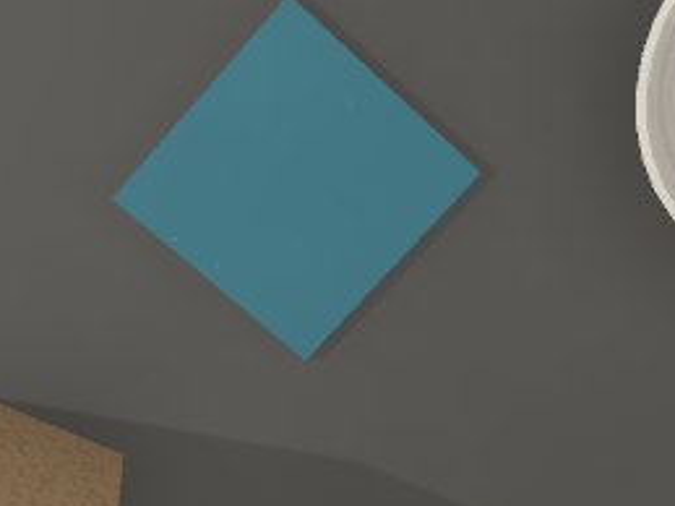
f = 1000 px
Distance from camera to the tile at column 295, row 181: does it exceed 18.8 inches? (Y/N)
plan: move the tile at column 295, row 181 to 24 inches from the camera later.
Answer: N
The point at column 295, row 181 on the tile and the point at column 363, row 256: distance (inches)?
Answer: 1.3 inches
